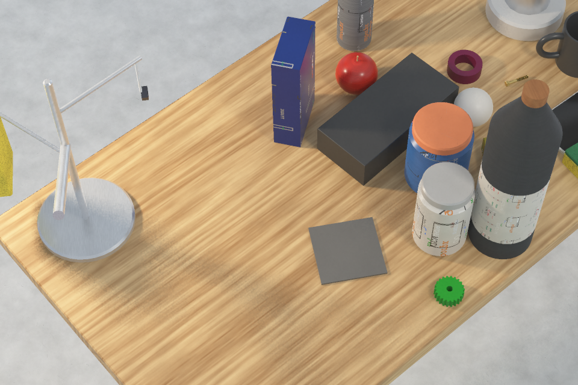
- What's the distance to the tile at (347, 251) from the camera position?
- 1.62 m
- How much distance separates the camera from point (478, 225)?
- 1.58 m
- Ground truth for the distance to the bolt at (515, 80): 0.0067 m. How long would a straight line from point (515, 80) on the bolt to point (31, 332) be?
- 1.15 m
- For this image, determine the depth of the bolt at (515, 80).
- It looks closer to 1.78 m, so I'd double-check that 0.0067 m.
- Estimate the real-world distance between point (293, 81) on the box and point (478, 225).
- 0.31 m
